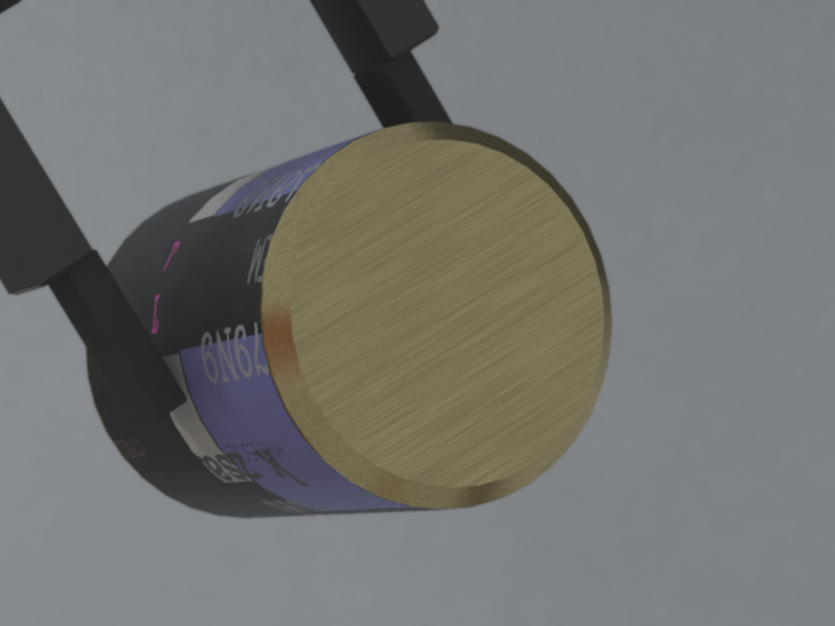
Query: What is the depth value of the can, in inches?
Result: 20.1
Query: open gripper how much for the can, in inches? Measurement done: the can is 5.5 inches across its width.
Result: 5.5
